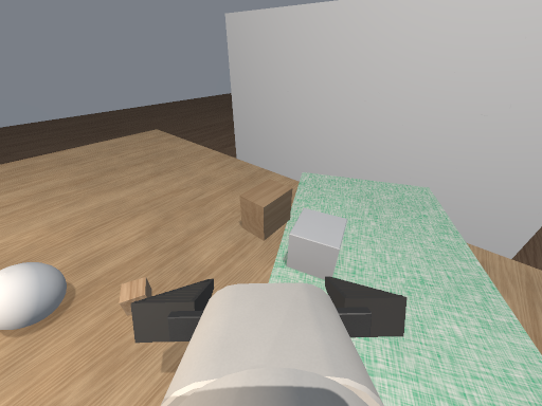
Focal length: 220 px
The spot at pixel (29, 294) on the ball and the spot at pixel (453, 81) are 30.3 inches apart.
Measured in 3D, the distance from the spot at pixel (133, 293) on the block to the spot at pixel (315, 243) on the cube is 7.2 inches.
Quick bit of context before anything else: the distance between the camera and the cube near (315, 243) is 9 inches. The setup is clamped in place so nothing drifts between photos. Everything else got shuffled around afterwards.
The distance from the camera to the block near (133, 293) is 8.3 inches.
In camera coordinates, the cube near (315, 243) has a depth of 9 inches.
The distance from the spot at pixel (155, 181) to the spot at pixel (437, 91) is 26.2 inches.
